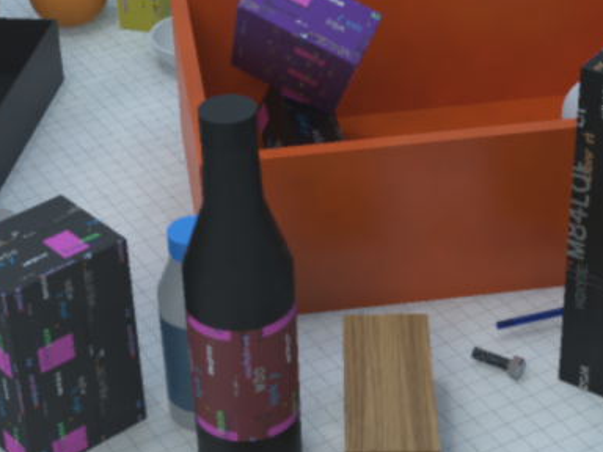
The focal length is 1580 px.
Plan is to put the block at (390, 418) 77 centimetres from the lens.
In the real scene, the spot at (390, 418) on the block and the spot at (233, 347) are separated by 9.9 centimetres, point to point.
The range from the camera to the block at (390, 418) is 86.3 centimetres.
